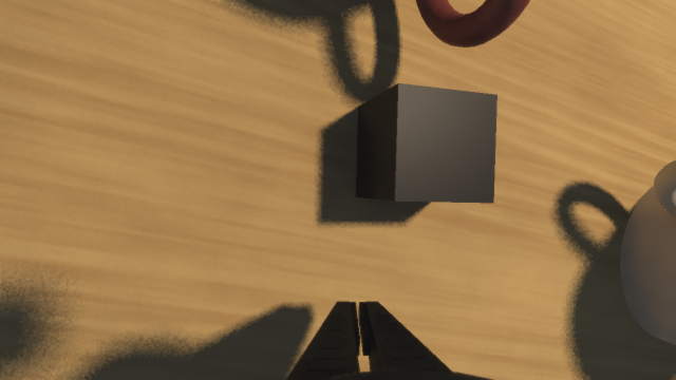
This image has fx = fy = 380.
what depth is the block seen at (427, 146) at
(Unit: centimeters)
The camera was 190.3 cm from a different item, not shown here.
11.5 cm
